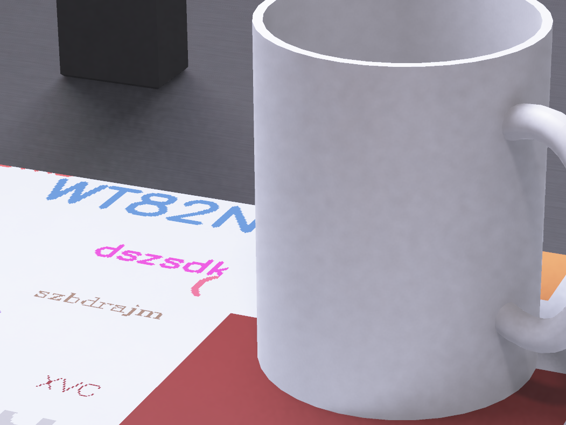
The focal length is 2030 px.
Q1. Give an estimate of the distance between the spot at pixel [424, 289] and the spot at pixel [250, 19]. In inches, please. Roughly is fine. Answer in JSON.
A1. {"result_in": 93}

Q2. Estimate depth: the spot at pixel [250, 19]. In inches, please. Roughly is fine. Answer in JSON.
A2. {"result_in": 115}

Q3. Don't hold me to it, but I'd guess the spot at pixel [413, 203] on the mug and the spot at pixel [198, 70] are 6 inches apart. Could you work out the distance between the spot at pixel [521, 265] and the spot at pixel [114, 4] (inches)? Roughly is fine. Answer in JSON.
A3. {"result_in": 82}

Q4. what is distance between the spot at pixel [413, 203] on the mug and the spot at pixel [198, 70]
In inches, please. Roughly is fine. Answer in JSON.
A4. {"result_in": 85}

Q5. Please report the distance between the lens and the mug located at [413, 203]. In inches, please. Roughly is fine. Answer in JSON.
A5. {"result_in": 22}

